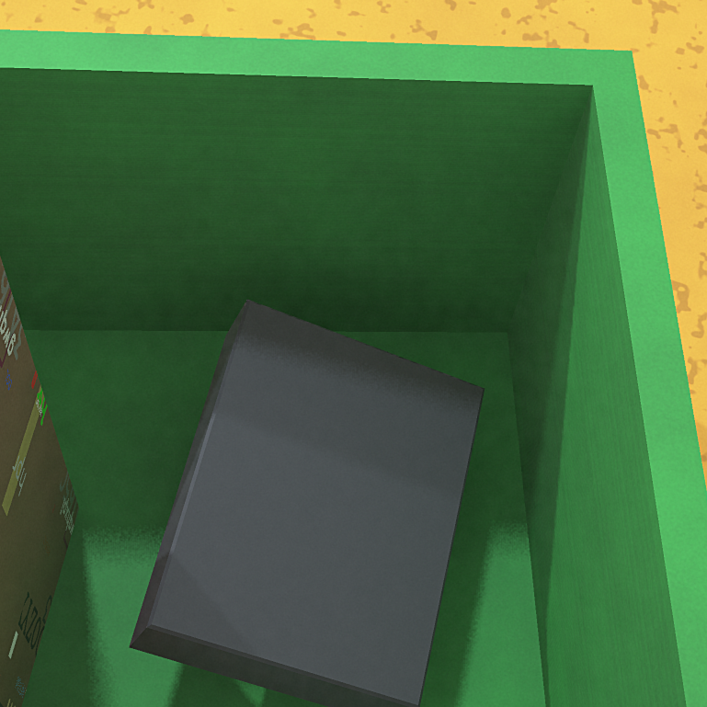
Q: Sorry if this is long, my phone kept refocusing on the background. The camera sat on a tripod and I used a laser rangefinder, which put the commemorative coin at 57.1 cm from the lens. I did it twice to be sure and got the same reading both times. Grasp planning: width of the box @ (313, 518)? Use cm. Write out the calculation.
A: Distance ≈ 33.0 cm
Opposite edges: (183, 471), (451, 555)
Apparent size = √((451 − 183)² + (555 − 471)²) = 281 px
Focal length ≈ 1300 px
Actual size = distance × apparent size / focal length = 33.0 × 281 / 1300 = 7.1 cm
